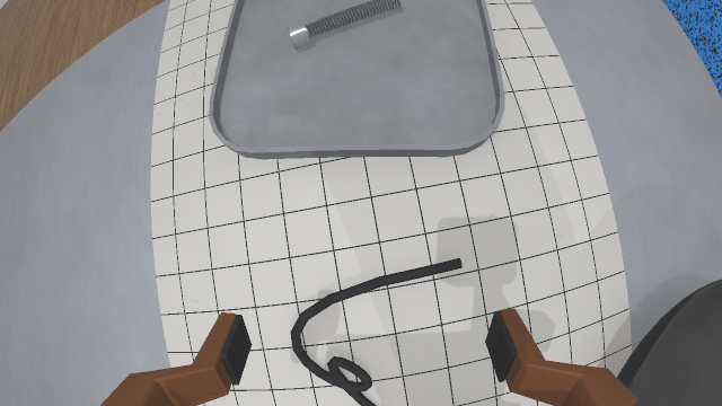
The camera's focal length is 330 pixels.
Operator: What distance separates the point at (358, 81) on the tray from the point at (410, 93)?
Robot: 3.4 cm
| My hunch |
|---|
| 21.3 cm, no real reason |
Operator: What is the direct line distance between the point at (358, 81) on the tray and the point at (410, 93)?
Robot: 3.4 cm
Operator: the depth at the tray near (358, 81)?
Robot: 20.8 cm
